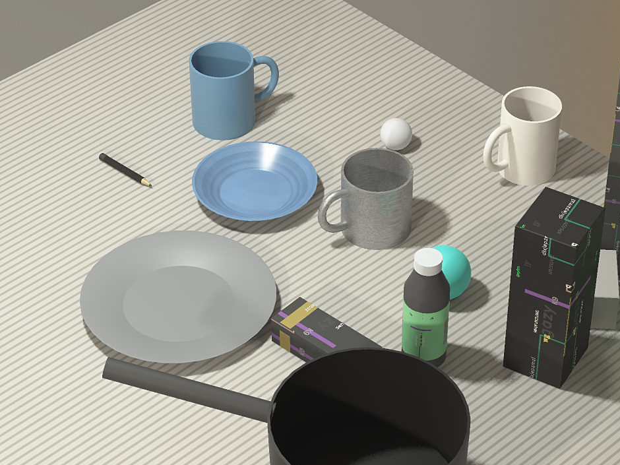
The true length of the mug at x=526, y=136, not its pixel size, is 0.12m.
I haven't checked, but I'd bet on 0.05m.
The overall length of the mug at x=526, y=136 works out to 0.12m.
